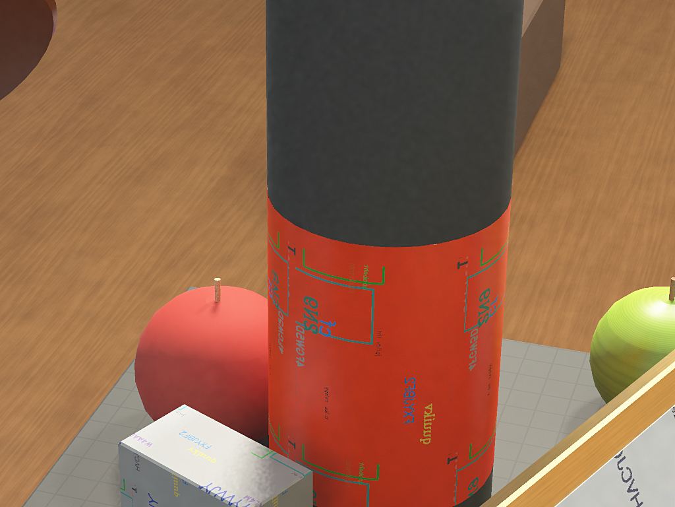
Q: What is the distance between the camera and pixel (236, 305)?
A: roughly 0.746 m
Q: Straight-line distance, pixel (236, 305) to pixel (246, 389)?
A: roughly 0.037 m
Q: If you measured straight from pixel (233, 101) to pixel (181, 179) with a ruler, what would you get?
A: roughly 0.294 m
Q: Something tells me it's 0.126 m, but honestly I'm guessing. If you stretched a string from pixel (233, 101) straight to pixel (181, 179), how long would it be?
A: roughly 0.294 m
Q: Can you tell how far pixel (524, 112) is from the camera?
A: roughly 2.77 m
